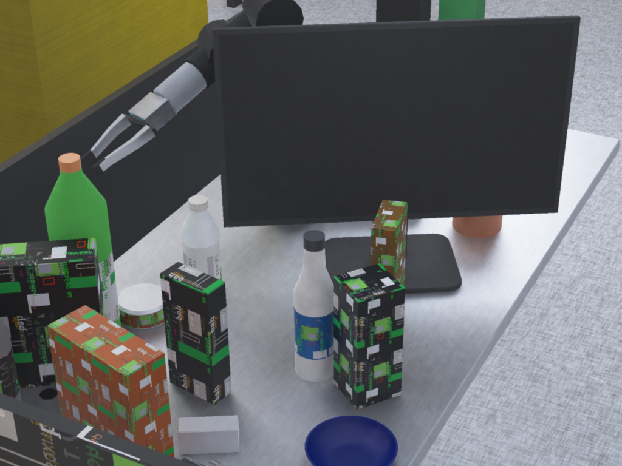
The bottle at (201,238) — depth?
5.9 feet.
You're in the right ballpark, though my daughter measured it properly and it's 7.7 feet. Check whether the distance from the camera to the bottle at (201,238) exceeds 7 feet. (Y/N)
Y.
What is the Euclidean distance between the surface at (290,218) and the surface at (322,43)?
1.3 feet.
